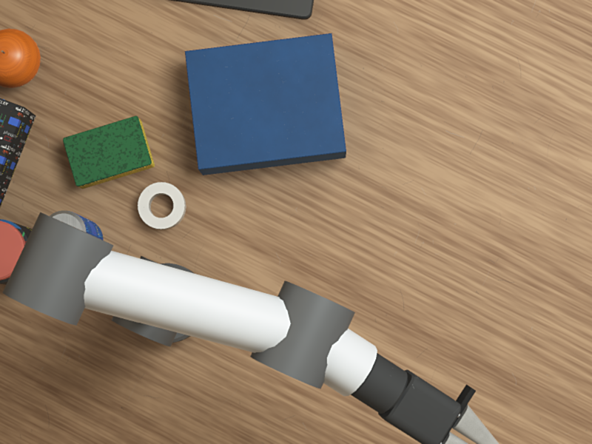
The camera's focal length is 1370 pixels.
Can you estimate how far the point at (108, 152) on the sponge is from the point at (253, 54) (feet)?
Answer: 0.7
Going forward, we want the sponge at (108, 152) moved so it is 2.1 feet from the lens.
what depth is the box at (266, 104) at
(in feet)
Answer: 5.6
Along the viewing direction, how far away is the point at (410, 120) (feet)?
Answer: 5.8
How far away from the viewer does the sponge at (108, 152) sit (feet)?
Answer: 5.7
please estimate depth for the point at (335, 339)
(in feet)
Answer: 4.4
